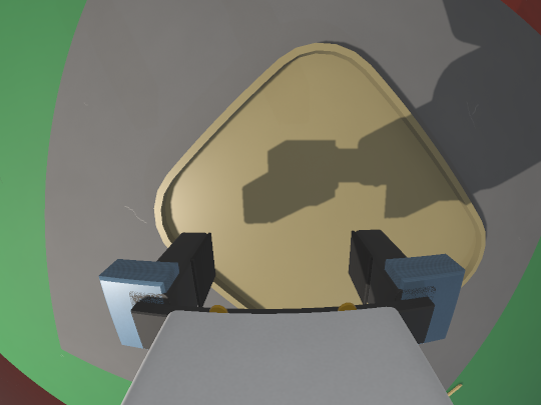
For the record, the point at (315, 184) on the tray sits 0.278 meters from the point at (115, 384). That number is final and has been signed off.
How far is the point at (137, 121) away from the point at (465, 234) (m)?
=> It comes to 0.233 meters.
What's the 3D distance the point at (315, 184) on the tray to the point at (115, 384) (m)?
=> I get 0.278 meters.
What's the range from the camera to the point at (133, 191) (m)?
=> That's 0.165 meters.
